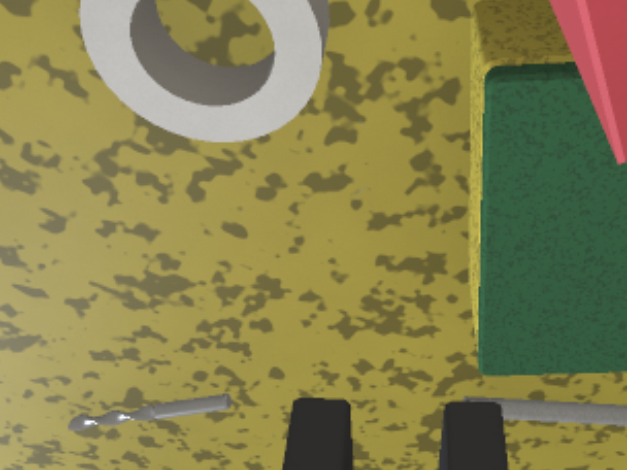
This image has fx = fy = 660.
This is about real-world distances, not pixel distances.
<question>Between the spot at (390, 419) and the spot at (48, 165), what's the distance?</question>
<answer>16.7 centimetres</answer>
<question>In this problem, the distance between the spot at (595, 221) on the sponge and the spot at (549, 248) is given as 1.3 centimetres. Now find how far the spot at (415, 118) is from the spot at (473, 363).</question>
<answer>11.7 centimetres</answer>
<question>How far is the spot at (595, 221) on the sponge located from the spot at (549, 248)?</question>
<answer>1.3 centimetres</answer>
